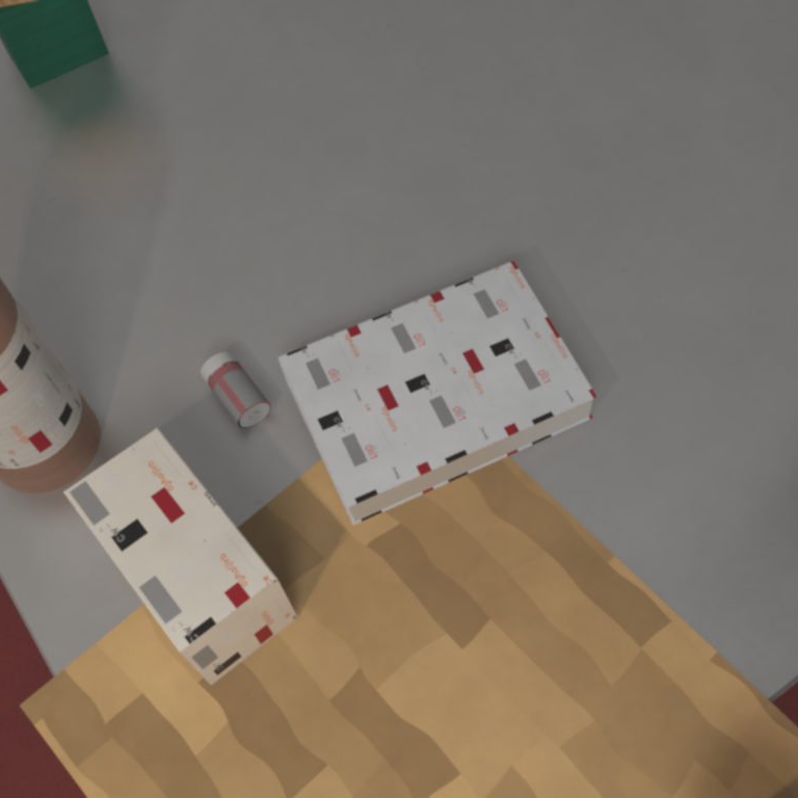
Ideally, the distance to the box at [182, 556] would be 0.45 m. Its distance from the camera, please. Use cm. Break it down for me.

Physical size: about 14.4 cm
Edge pixels: (111, 459), (254, 650)
Size in the image = sqrt((254 - 111)^2 + (650 - 459)^2) = 239 px
Focal length: about 1090 px
Depth = focal length * physical size / size in the image = 1090 * 14.4 / 239 = 65.7 cm
